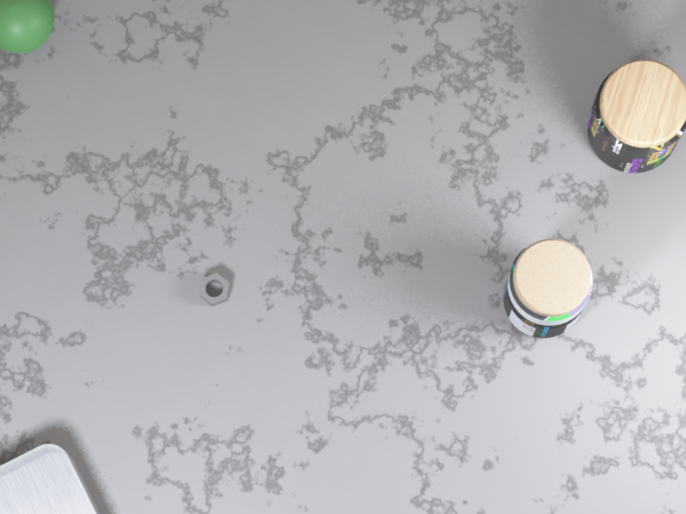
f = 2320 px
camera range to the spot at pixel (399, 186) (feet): 7
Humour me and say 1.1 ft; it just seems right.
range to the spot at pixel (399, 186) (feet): 7
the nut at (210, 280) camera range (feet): 7
